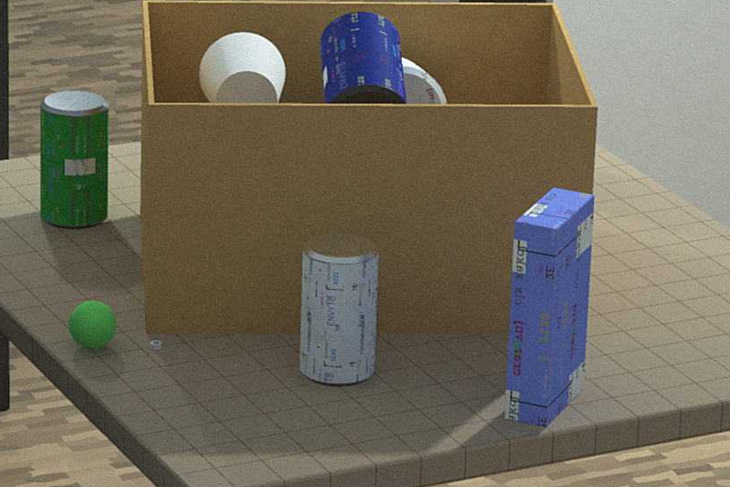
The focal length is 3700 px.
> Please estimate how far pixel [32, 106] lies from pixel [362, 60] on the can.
~2.9 m
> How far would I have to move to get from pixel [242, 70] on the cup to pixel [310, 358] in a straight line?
~0.32 m
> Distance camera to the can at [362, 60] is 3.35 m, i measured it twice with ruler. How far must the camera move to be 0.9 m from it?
2.45 m
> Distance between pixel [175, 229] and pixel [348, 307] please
~0.19 m
